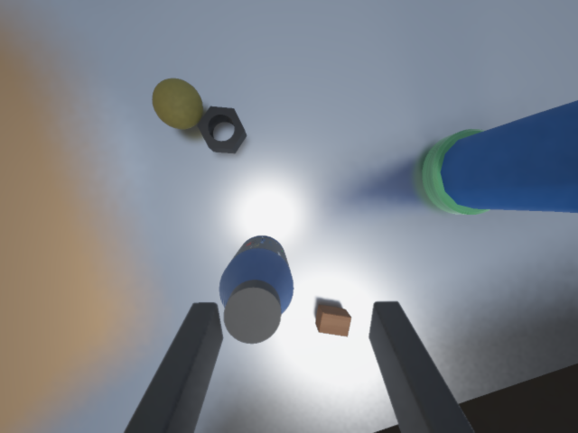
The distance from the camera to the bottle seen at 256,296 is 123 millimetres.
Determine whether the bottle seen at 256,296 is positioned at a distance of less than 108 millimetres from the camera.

no

